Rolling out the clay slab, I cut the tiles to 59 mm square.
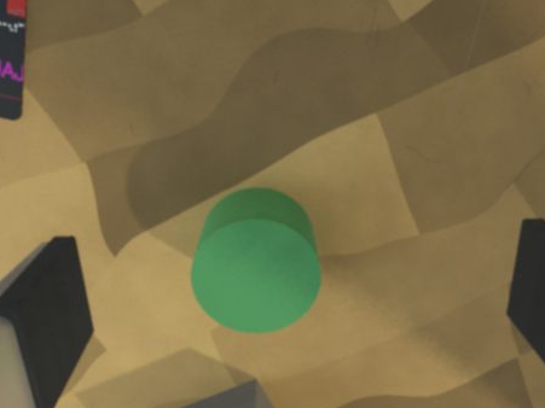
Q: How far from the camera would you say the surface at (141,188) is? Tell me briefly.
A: 196 mm, roughly.
